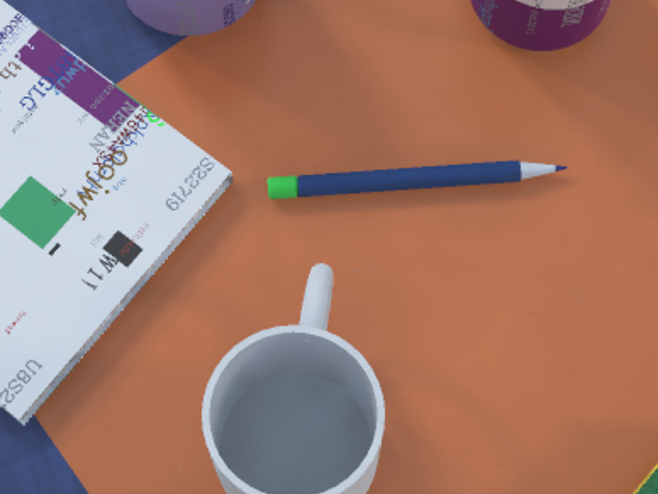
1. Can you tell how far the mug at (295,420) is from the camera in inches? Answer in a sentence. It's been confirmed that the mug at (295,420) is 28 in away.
The mug at (295,420) sits 28 in from the camera.
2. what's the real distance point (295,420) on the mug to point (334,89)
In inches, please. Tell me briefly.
Straight-line distance, point (295,420) on the mug to point (334,89): 6.4 in.
